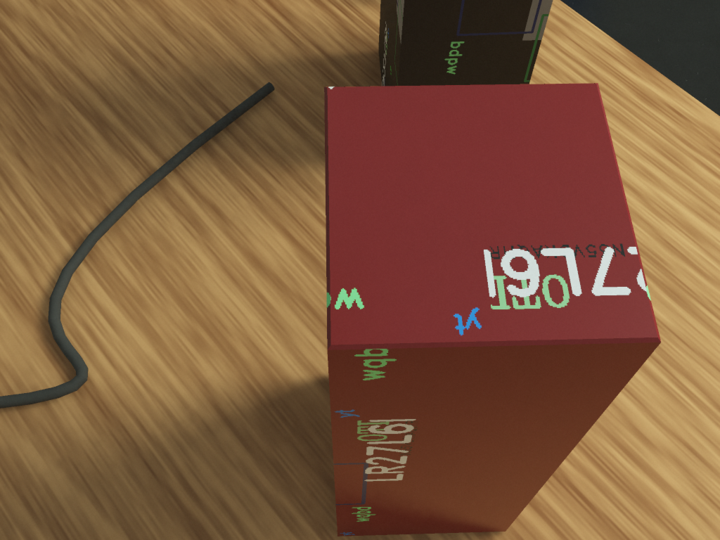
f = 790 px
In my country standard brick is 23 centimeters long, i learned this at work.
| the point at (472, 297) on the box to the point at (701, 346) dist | 25 centimeters |
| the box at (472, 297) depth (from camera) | 17 centimeters |
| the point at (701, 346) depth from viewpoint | 37 centimeters |
